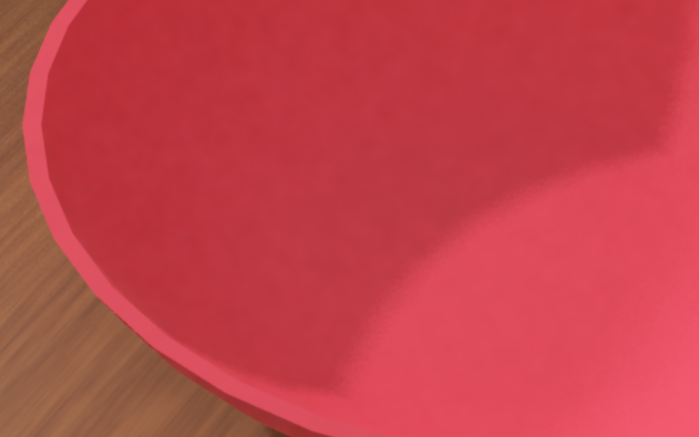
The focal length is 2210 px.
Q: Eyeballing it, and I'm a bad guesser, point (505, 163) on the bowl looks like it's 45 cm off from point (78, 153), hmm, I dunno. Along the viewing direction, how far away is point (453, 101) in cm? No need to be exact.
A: Approx. 42 cm
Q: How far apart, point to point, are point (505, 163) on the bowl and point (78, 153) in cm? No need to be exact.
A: Approx. 8 cm
